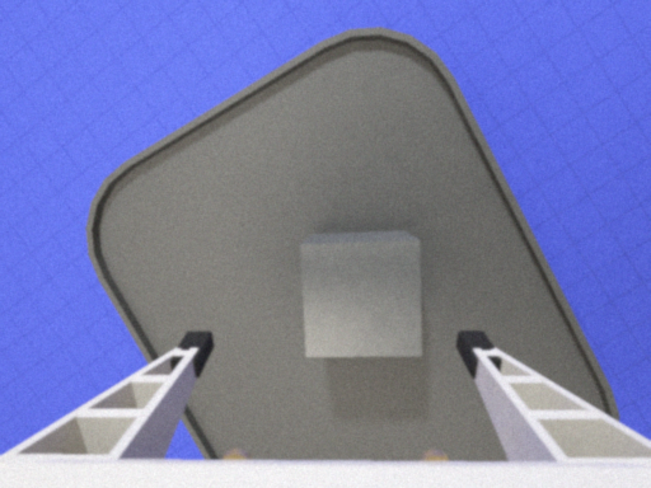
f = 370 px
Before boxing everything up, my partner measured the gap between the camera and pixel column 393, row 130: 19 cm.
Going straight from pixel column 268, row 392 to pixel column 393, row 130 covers 15.8 cm.
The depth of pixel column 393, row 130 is 19 cm.
